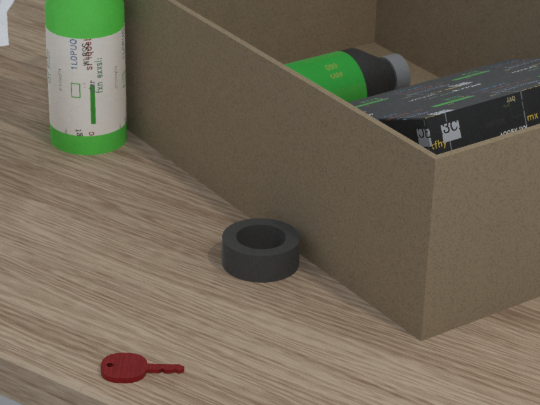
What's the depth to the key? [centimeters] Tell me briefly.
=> 94 cm or so.
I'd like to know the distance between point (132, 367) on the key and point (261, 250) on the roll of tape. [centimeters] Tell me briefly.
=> They're about 13.3 cm apart.
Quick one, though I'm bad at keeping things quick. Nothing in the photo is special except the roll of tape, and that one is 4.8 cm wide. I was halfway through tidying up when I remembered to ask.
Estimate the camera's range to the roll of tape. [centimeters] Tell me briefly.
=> It's 102.5 cm away.
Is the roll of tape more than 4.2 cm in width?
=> yes
